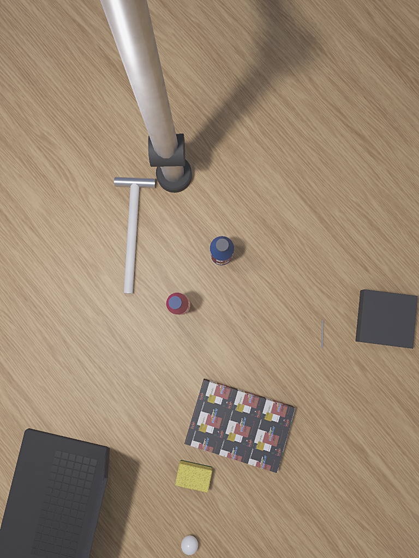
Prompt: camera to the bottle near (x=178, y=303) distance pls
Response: 104.8 centimetres

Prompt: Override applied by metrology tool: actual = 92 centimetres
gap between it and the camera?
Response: 92 centimetres

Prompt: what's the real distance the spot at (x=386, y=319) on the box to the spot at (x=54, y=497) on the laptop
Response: 85.2 centimetres

